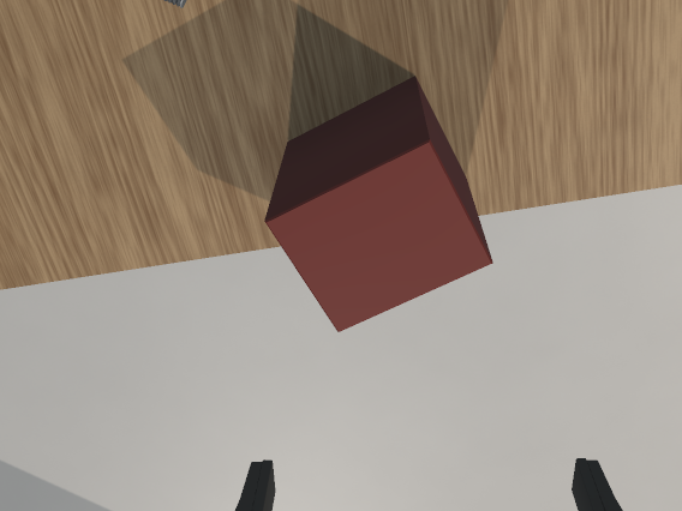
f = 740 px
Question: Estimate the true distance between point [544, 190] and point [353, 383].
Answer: They're about 12 centimeters apart.

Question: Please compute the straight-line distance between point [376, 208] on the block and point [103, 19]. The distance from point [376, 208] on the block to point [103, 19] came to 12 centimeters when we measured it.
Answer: It's 12 centimeters, as stated.

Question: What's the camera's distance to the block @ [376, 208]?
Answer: The camera is 20.6 centimeters from the block @ [376, 208].

